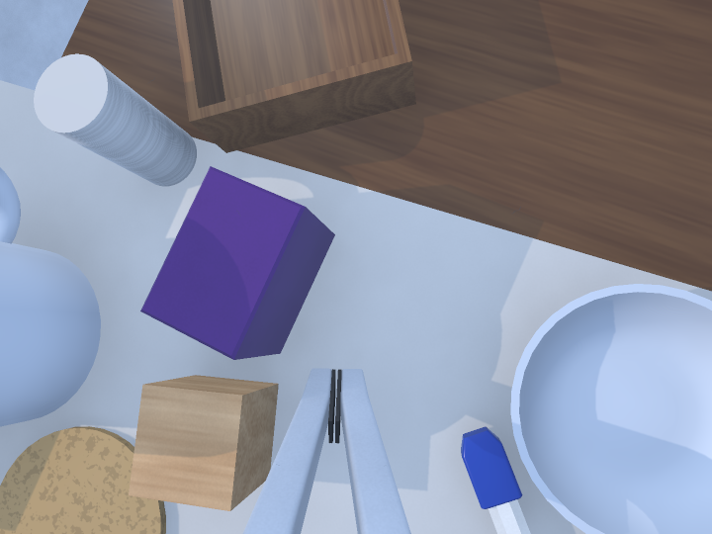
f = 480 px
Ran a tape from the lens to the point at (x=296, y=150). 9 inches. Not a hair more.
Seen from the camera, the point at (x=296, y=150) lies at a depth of 9 inches.
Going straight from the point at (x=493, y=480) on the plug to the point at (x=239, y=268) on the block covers 5 inches.
